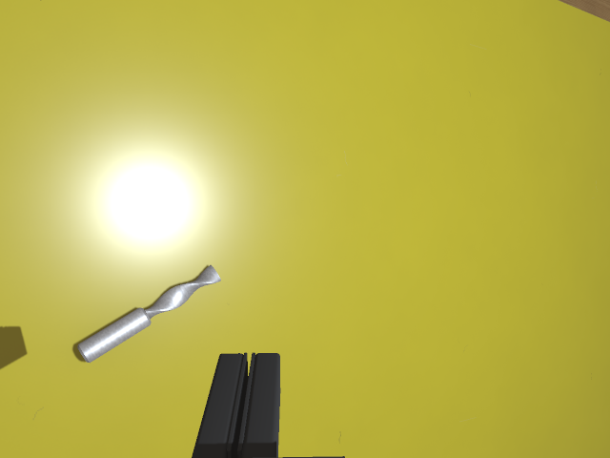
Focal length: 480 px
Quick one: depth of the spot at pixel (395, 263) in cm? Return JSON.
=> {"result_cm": 35.4}
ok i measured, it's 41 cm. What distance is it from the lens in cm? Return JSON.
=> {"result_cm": 41}
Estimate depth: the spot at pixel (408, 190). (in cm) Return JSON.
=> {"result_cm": 41.6}
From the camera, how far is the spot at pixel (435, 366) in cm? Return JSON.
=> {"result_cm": 43.6}
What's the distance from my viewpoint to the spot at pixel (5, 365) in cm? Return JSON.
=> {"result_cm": 27}
